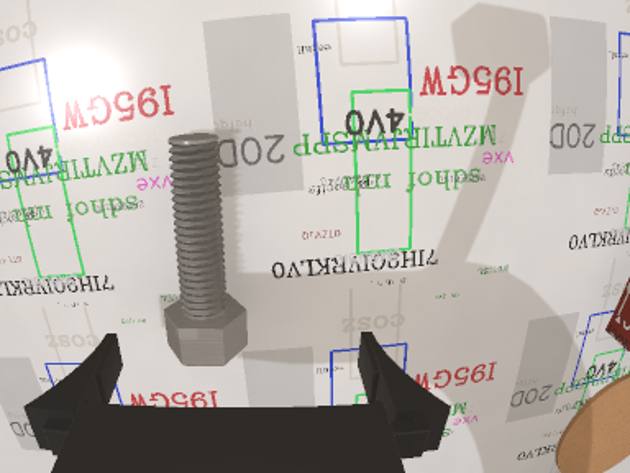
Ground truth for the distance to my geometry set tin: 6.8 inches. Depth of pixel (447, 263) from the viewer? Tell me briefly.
That's 8.6 inches.
